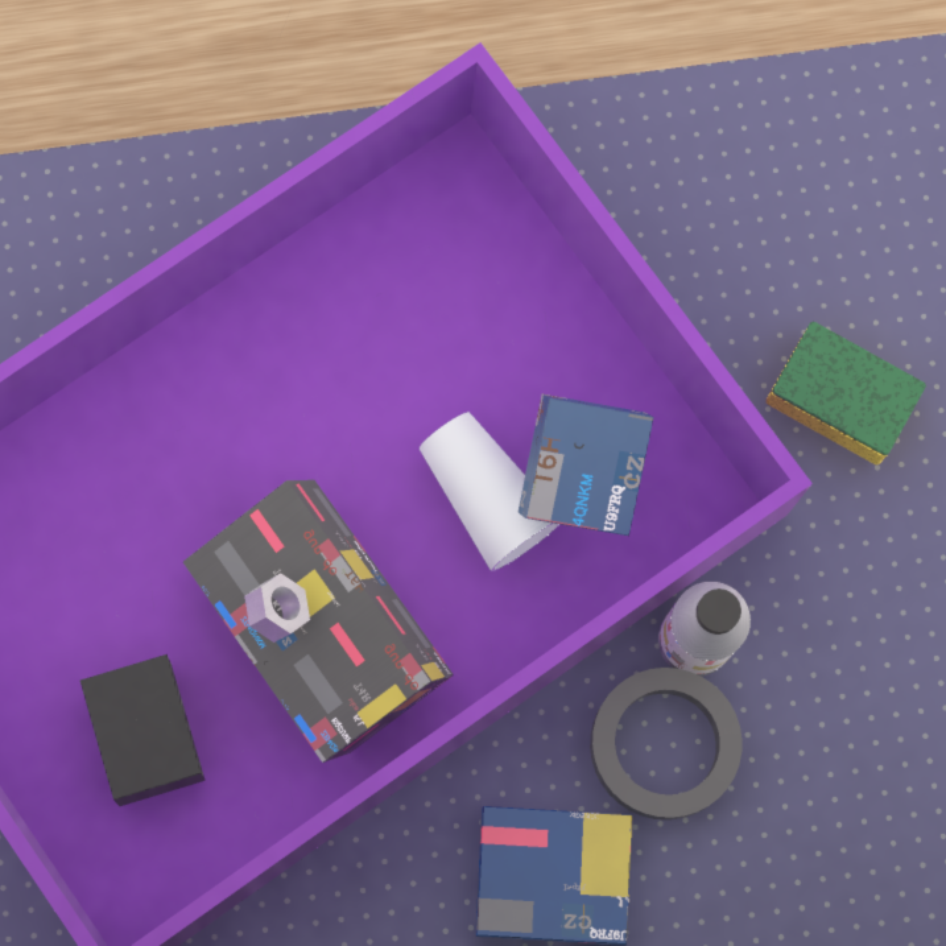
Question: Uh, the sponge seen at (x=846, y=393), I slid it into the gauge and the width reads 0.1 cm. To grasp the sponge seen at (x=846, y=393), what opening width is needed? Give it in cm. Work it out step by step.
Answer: 0.1 cm can't be right, so I'll go by the picture.
Depth ≈ 210.7 cm
Edge pixels: (788, 361), (903, 425)
Apparent size = √((903 - 788)² + (425 - 361)²) = 132 px
Focal length ≈ 2860 px
Actual size = depth · apparent size / focal length = 210.7 · 132 / 2860 = 9.7 cm
